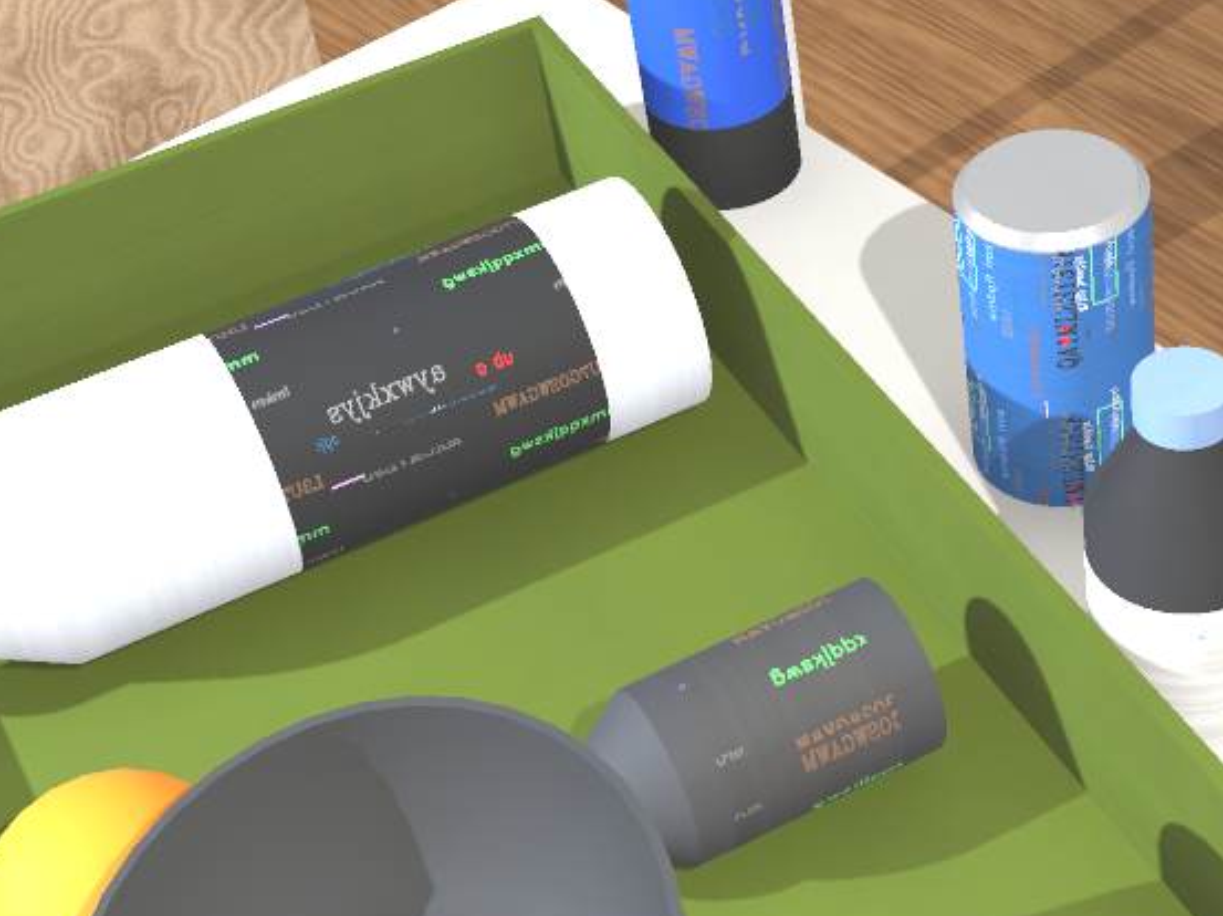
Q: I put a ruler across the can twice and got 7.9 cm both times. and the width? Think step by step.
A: Actual size: about 7.9 cm (given)
So the width is 7.9 cm.
